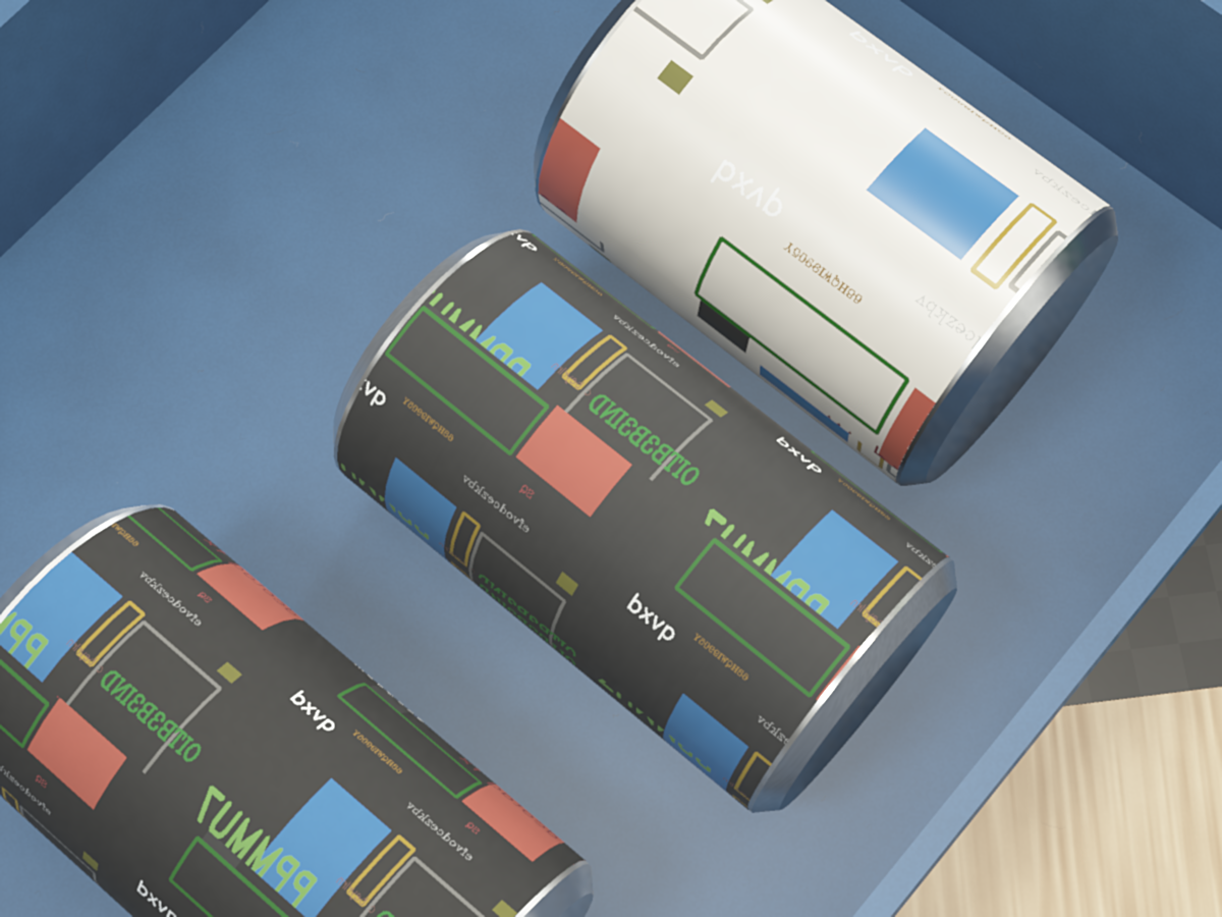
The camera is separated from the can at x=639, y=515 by 0.449 metres.
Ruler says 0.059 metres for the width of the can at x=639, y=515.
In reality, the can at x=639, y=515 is 0.059 metres wide.
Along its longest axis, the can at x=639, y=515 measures 0.118 metres.
